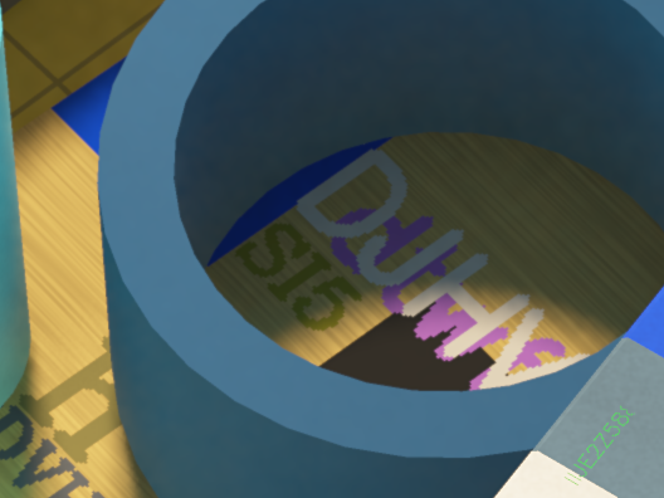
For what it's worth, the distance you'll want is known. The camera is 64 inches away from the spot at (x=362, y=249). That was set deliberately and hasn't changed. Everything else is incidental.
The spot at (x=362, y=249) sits 64 inches from the camera.
